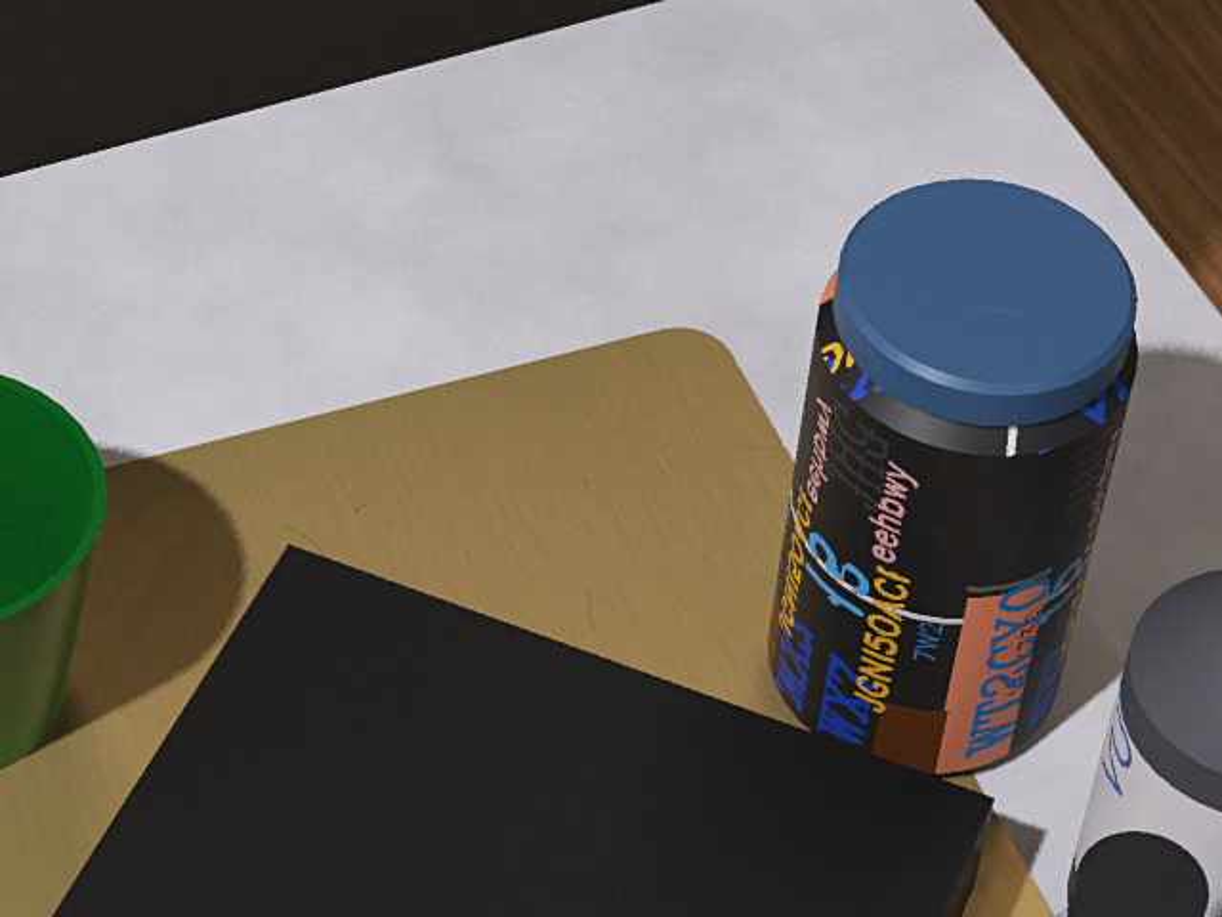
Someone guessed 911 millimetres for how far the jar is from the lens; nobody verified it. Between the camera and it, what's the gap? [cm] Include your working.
Actual size ≈ 7.8 cm
Opposite edges: (799, 438), (1100, 509)
Apparent size = √((1100 − 799)² + (509 − 438)²) = 309 px
Focal length ≈ 3810 px
Distance = focal length × actual size ÷ apparent size = 3810 × 7.8 ÷ 309 = 96.2 cm
